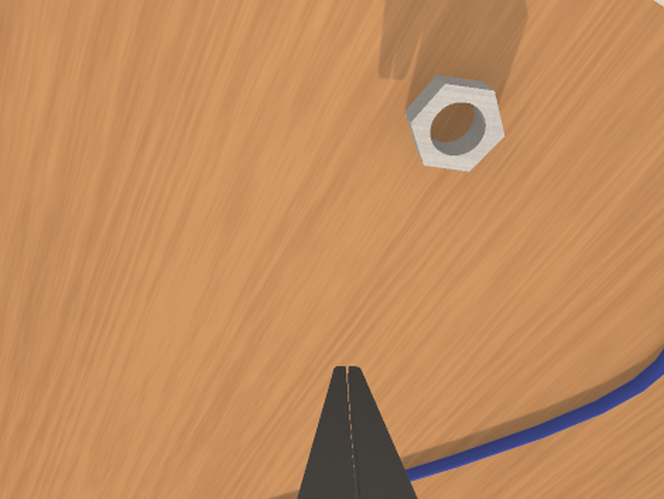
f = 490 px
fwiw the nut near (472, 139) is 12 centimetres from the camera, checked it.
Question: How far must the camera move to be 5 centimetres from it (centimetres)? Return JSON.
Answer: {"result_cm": 7}

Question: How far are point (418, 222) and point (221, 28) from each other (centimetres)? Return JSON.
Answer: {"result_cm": 7}

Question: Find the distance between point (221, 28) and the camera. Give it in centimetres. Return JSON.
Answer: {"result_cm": 11}

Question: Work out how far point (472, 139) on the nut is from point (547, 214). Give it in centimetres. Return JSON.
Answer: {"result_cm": 3}

